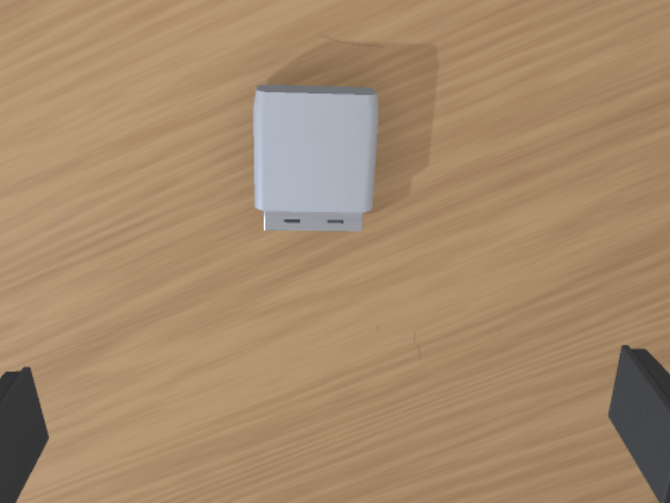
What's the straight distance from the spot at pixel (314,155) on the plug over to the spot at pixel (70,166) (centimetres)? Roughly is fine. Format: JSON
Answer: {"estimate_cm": 8}
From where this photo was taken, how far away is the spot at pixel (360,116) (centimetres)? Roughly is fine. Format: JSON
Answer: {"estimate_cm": 20}
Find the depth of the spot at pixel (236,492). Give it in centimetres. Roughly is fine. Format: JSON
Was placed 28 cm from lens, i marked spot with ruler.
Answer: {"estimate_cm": 28}
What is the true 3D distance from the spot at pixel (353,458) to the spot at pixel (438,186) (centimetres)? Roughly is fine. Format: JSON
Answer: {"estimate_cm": 12}
